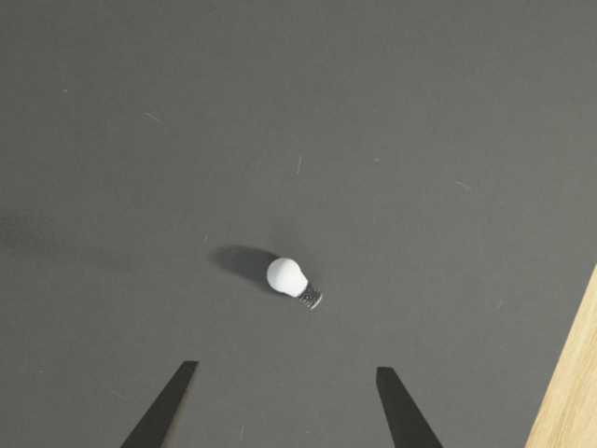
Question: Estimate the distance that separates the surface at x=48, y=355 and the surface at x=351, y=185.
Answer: 22.1 centimeters.

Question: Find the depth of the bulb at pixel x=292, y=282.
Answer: 21.7 centimeters.

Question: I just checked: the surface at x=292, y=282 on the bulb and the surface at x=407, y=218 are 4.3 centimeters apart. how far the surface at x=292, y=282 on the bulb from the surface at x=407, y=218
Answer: 4.3 centimeters.

